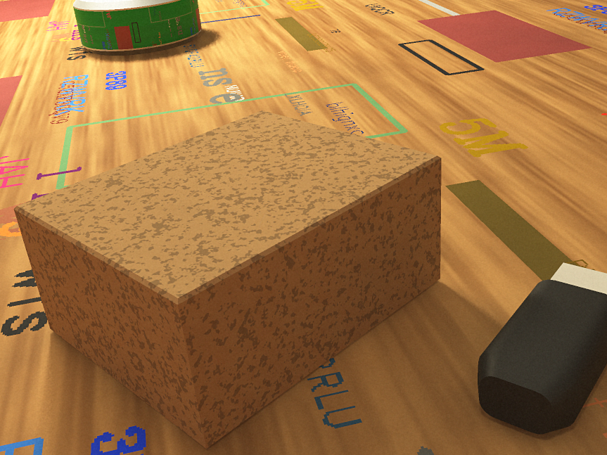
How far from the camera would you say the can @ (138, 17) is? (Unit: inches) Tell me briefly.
18.5 inches or so.

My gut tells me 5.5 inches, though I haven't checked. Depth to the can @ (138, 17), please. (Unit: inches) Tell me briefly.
Maybe 18.5 inches.

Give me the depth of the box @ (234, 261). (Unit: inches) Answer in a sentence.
It's about 5.9 inches away.

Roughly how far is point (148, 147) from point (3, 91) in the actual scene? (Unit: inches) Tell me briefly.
Approximately 6.2 inches.

